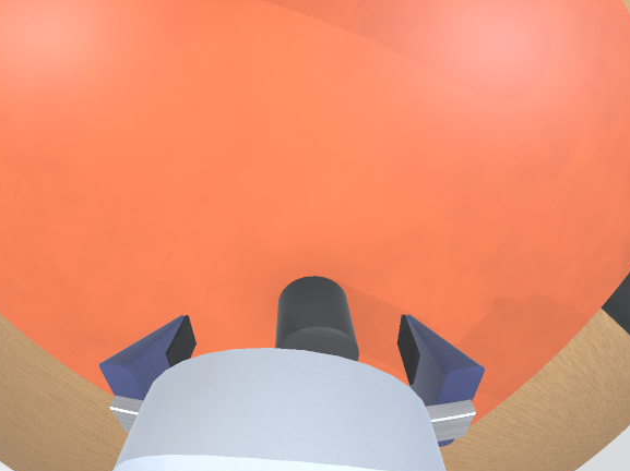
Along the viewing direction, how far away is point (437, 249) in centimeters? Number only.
18.7
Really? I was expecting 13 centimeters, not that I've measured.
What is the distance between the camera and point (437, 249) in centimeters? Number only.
18.7
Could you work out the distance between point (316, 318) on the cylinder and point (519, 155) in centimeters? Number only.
14.6
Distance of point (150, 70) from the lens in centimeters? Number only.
13.8
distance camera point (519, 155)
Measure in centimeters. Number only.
16.5
